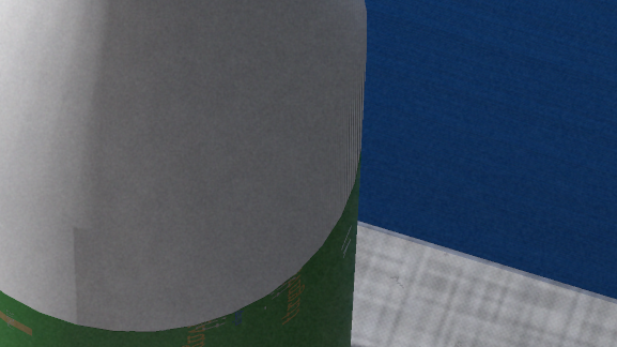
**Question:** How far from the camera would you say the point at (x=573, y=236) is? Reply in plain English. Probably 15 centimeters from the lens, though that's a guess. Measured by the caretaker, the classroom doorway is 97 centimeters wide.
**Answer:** Roughly 184.8 centimeters.

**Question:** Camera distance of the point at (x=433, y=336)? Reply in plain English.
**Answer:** That's 109.2 centimeters.

